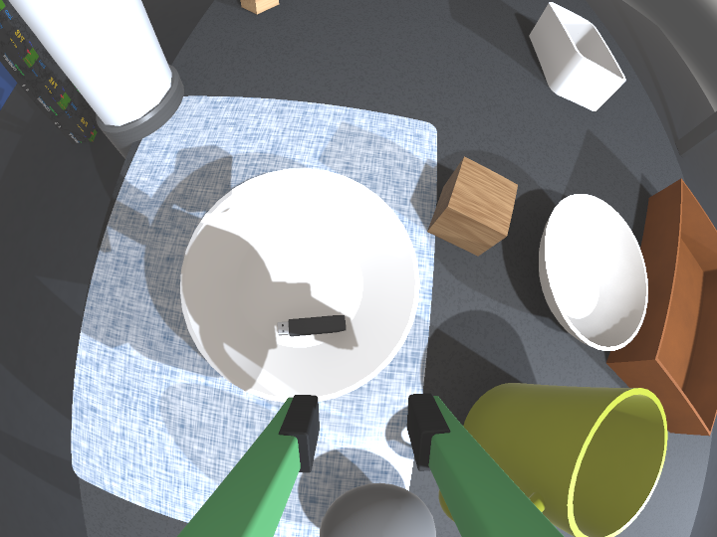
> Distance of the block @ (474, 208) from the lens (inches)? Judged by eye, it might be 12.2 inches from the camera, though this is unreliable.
7.6
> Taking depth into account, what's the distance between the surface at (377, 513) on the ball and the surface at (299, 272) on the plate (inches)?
5.9
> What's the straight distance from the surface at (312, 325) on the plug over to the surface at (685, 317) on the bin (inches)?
16.3
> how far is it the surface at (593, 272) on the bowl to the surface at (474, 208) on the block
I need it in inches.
5.8
